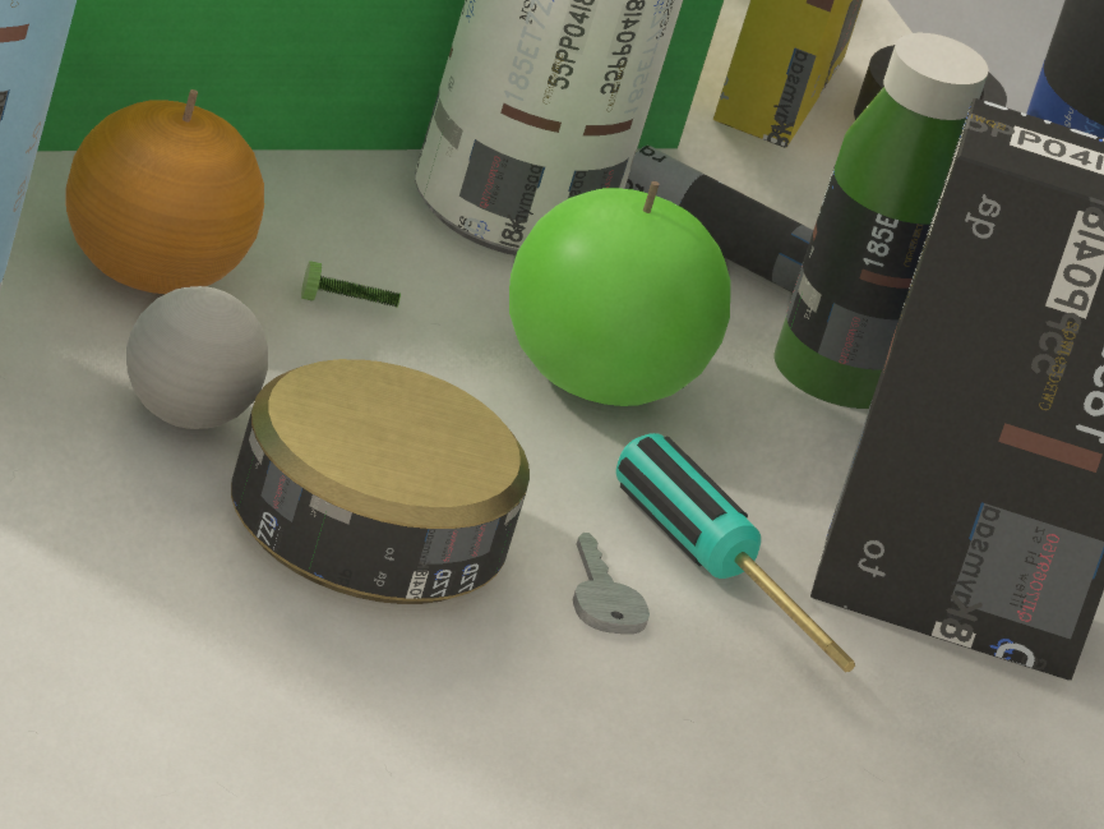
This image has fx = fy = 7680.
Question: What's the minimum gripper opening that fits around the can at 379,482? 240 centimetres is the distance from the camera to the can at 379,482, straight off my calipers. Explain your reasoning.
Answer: Depth = 240.0 cm, as given
Edges: (242, 440), (516, 522)
Apparent size = √((516 - 242)² + (522 - 440)²) = 286 px
Actual size = depth × apparent size / focal length = 240.0 × 286 / 7680 = 8.9 cm
